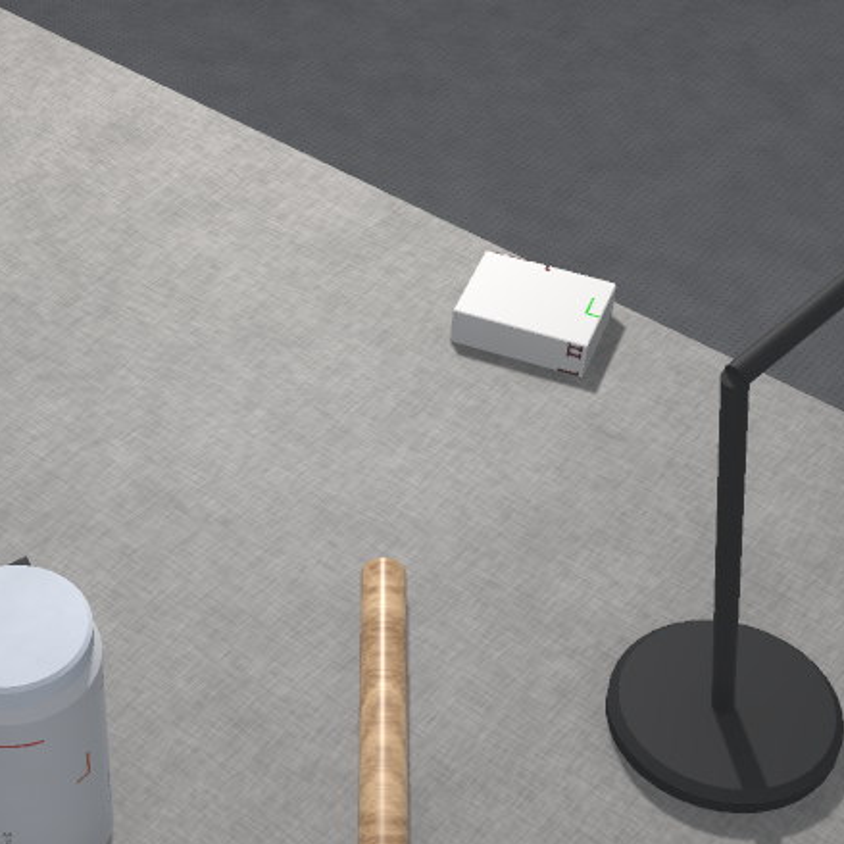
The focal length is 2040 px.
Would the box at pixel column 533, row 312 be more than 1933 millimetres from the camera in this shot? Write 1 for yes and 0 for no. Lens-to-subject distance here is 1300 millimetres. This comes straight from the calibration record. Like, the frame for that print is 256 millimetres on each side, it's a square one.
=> 0.
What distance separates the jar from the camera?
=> 927 millimetres.
